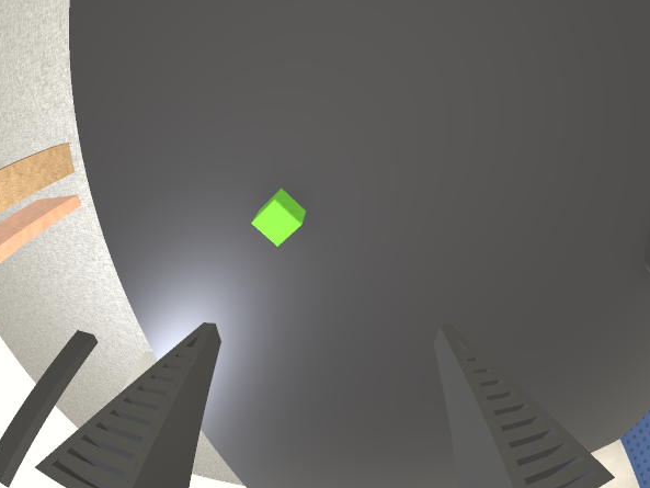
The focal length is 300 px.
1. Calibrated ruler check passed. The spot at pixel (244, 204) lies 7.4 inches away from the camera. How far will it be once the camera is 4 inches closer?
3.4 inches.
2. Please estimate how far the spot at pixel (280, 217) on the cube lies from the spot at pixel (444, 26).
Approximately 5.8 inches.
